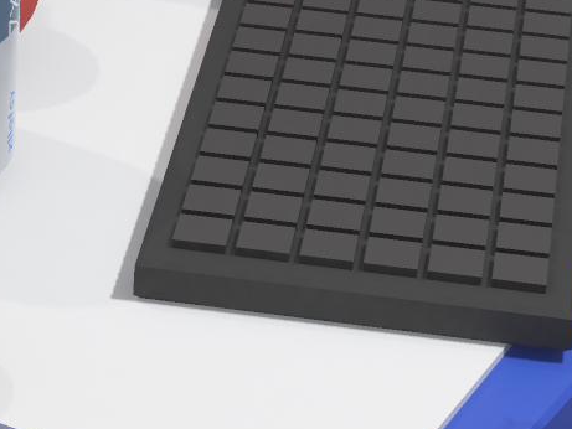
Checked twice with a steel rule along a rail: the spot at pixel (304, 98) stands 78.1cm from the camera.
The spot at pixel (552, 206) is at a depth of 74.1cm.
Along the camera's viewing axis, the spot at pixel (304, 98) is 78.1cm out.
